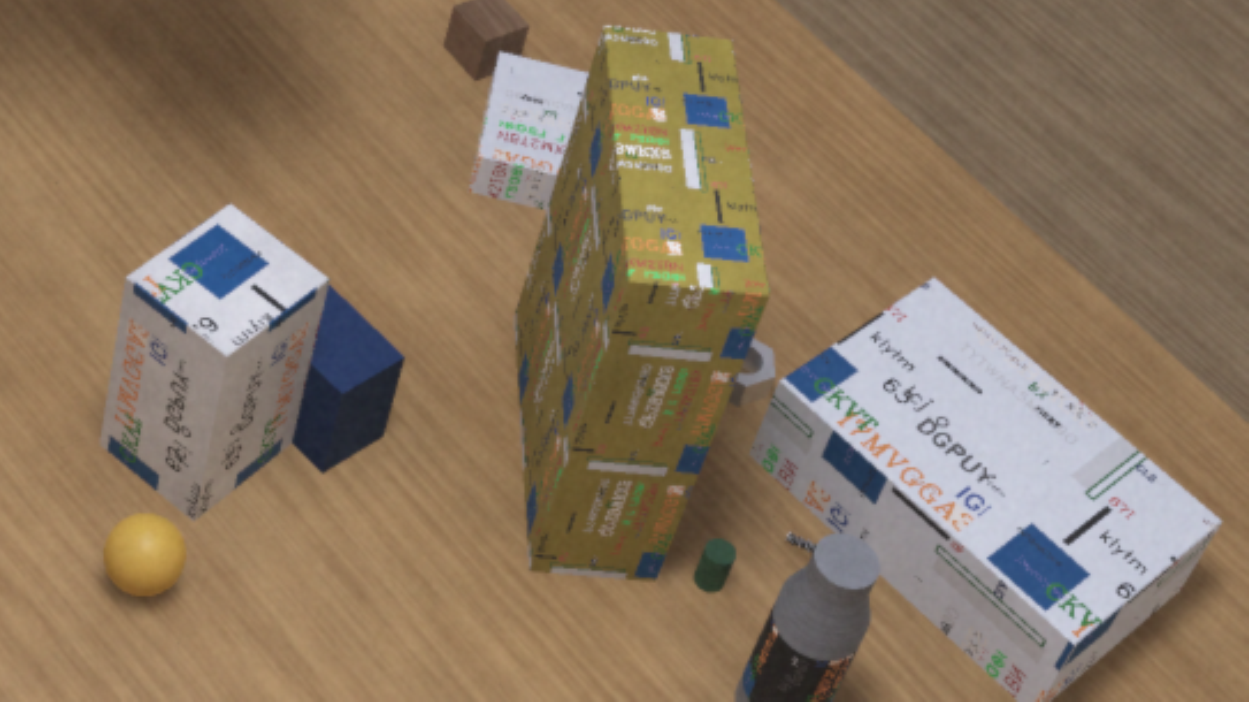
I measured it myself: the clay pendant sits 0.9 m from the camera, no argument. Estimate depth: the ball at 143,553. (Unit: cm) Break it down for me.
Actual span ≈ 3.6 cm
Opposite edges: (104, 554), (185, 554)
Span in pixels = 185 - 104 = 81 px
Focal length ≈ 2790 px
Distance from the camera = focal length × actual span / span in pixels = 2790 × 3.6 / 81 = 124.0 cm
